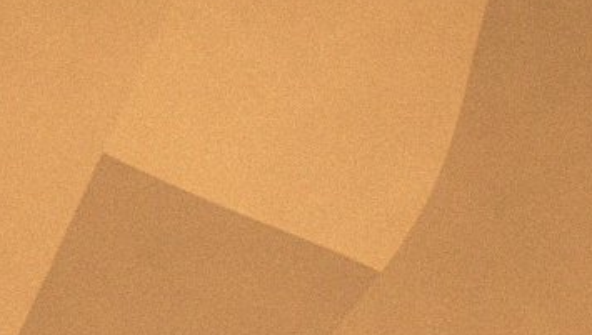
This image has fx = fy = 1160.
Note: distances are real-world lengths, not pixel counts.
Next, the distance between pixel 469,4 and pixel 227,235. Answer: 0.05 metres
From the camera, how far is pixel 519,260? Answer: 0.19 metres
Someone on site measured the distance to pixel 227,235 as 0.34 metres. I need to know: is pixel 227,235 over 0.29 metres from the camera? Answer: Yes
